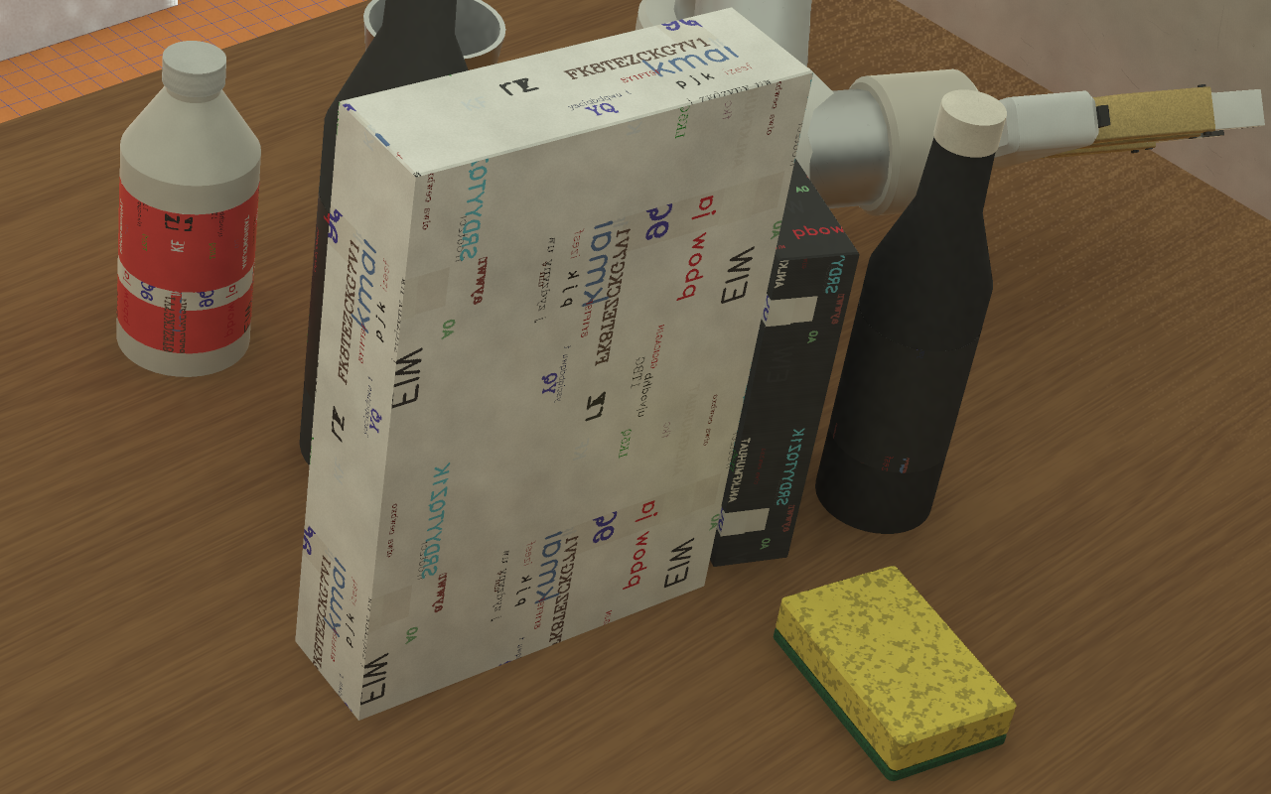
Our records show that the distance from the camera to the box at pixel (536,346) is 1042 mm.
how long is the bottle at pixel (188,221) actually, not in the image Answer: 174 mm.
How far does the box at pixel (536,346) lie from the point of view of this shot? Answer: 1042 mm.
